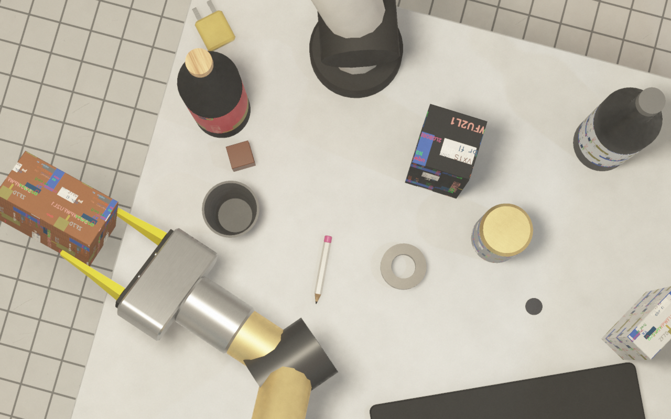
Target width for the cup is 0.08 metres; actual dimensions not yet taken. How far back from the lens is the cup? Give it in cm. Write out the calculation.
Physical size: about 7.4 cm
Edges: (202, 209), (259, 209)
Size in the image = 259 - 202 = 57 px
Focal length: about 1380 px
Depth = focal length * physical size / size in the image = 1380 * 7.4 / 57 = 179.2 cm
